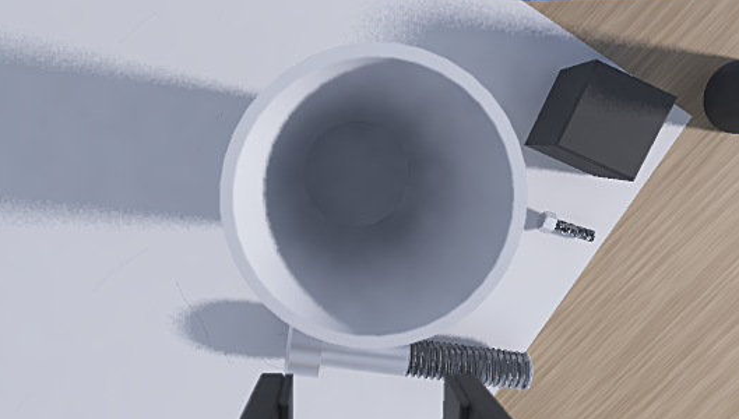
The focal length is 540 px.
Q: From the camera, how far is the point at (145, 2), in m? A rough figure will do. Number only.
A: 0.21
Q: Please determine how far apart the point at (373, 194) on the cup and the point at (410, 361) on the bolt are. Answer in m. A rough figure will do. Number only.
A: 0.07
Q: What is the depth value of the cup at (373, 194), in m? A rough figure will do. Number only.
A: 0.22
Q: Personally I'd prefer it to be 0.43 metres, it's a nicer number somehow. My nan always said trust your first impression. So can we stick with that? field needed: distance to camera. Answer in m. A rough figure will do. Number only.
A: 0.22
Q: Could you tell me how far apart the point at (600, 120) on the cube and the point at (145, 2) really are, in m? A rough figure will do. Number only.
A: 0.17
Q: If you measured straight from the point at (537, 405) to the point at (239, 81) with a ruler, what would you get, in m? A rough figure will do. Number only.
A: 0.19
